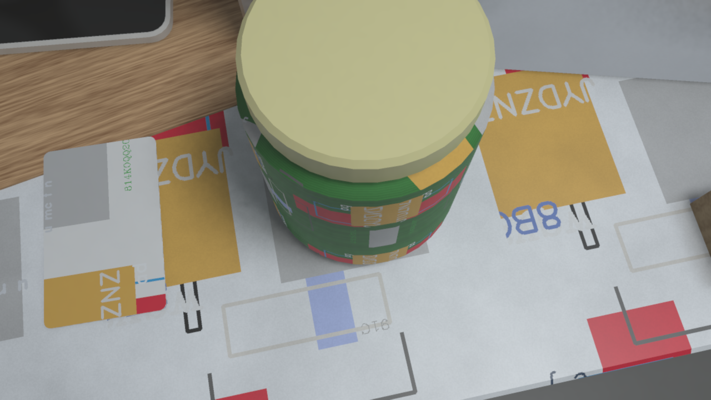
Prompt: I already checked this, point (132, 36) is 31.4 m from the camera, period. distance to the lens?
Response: I think there's been a mix-up: it looks like 31.4 cm, not 31.4 m.

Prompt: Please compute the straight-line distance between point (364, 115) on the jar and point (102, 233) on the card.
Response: 16.4 cm

